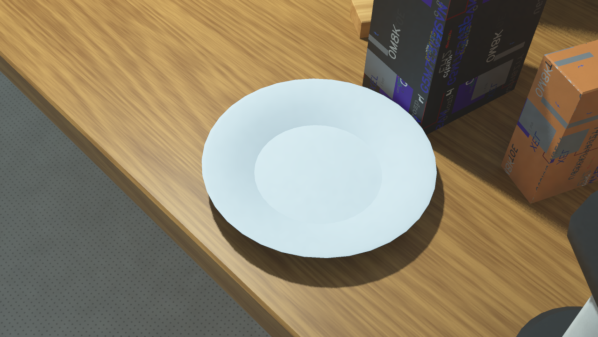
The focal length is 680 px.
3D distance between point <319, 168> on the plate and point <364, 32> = 142 mm.
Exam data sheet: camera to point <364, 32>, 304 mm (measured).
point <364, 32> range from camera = 304 mm.
